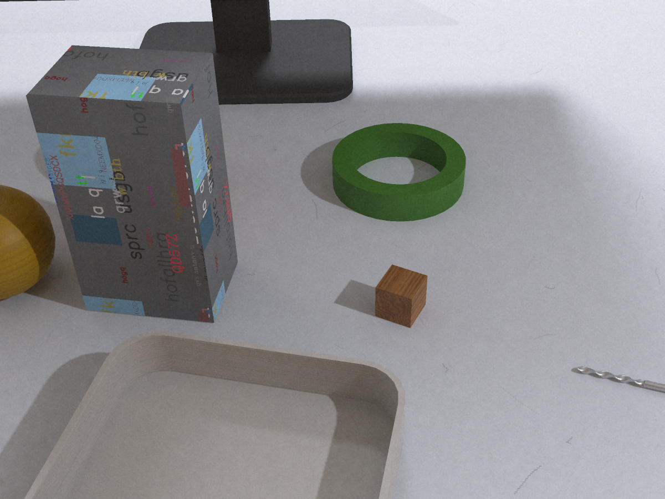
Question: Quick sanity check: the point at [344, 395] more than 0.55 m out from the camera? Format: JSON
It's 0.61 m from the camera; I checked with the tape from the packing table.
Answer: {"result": true}

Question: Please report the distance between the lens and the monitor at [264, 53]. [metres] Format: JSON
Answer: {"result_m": 1.035}

